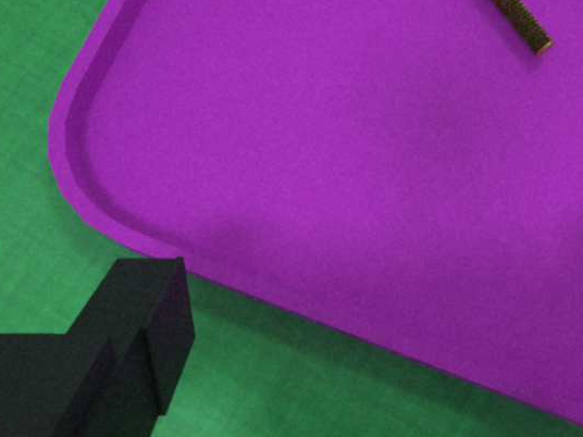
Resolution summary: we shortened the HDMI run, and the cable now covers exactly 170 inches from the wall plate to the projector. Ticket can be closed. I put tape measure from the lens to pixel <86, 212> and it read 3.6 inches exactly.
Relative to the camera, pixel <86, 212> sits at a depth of 3.6 inches.
